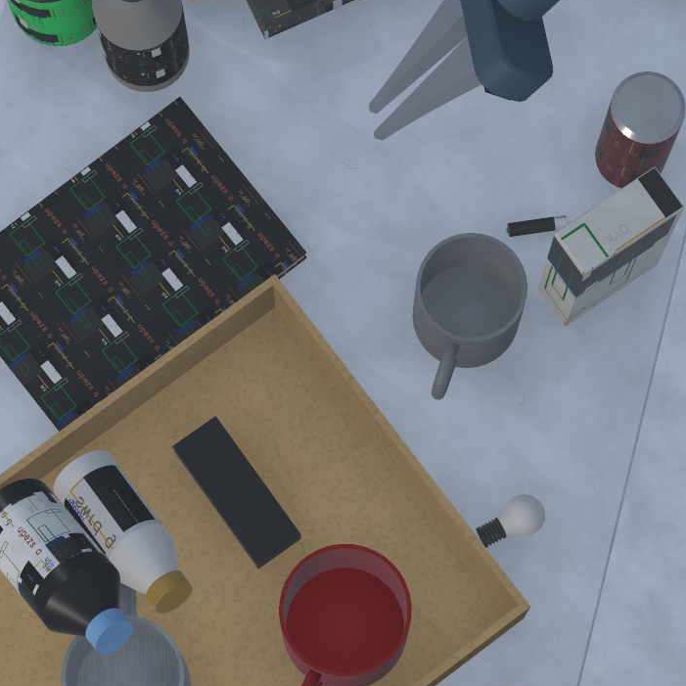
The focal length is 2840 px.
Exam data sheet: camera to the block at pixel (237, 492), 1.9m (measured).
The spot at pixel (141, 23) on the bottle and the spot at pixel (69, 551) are 0.4m apart.
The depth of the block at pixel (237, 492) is 1.9m.
